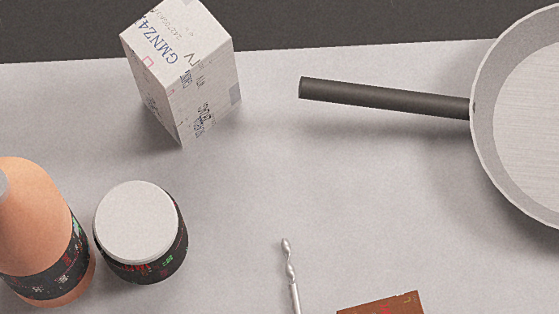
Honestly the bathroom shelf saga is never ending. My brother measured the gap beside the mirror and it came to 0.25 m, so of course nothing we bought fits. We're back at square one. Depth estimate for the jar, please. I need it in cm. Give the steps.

Physical size ~ 8.3 cm
Opposite edges: (102, 256), (179, 208)
Size in pixels = sqrt((179 - 102)**2 + (256 - 208)**2) = 91 px
Focal length ~ 1640 px
Depth = focal length * physical size / size in pixels = 1640 * 8.3 / 91 = 149.6 cm
